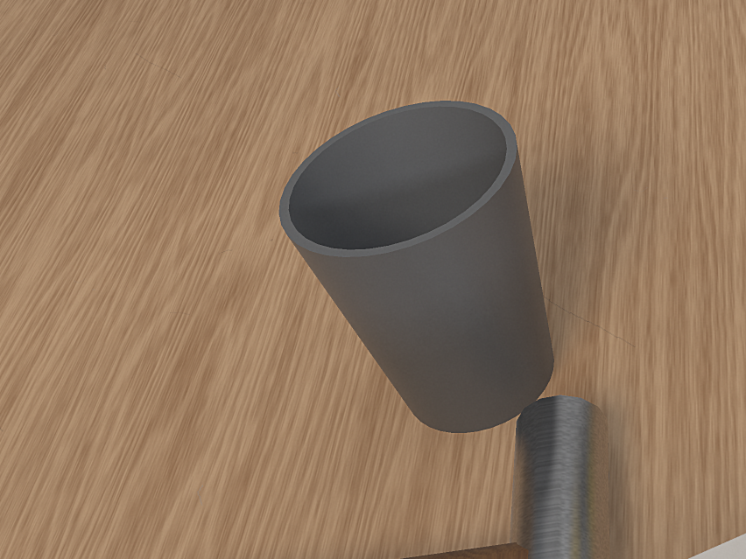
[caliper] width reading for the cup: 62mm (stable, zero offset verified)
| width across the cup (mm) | 62 |
